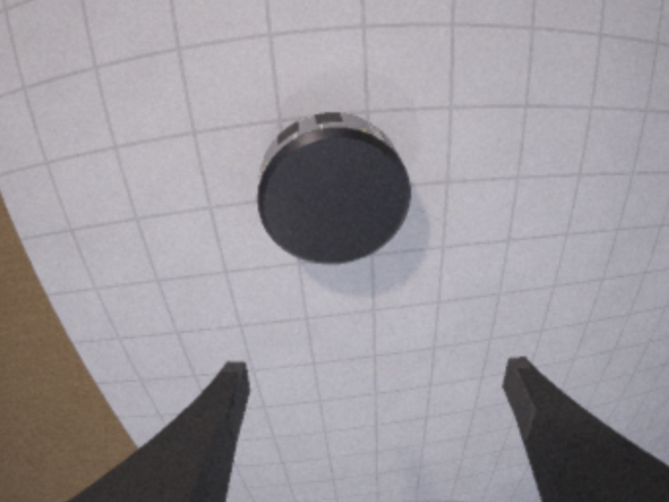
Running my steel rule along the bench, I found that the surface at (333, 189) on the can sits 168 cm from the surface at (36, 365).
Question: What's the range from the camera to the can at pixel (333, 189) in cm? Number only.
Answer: 24.7

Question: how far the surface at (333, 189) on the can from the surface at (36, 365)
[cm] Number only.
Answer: 168

